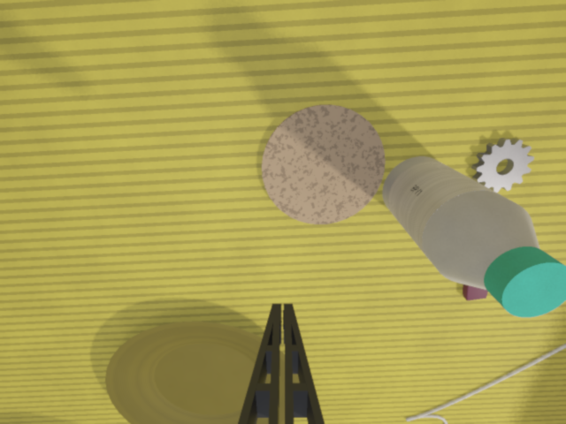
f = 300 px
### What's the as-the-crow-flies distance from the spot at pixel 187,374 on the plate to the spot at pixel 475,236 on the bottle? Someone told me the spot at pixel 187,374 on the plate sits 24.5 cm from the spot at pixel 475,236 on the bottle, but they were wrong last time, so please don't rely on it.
32.5 cm

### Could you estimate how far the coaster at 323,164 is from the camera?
23.4 cm

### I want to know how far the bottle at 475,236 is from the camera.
14.8 cm

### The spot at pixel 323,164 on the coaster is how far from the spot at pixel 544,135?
17.2 cm

